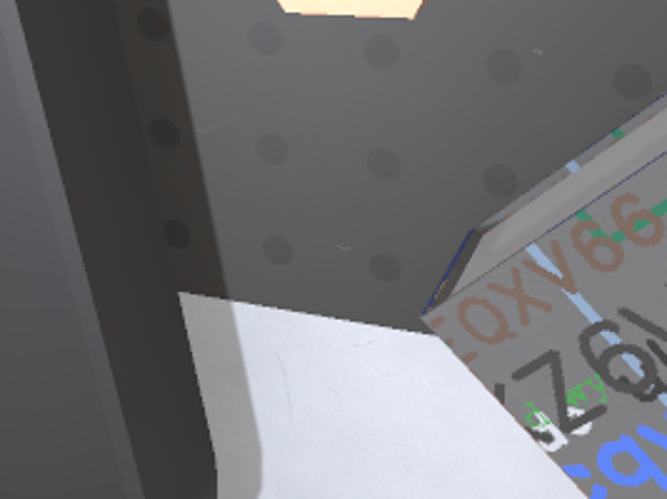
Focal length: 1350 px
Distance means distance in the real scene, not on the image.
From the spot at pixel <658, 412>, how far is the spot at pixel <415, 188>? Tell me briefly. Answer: About 64 mm, straight-line.
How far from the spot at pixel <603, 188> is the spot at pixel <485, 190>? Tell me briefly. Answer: About 37 mm apart.
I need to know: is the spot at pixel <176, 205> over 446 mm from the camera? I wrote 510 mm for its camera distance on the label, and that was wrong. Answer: No
